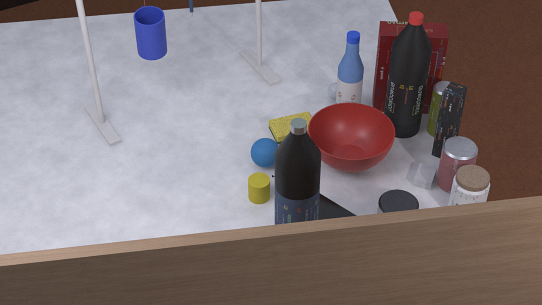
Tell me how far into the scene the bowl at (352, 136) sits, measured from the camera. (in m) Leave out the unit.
1.89
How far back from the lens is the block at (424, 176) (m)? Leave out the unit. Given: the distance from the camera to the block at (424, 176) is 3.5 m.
3.5
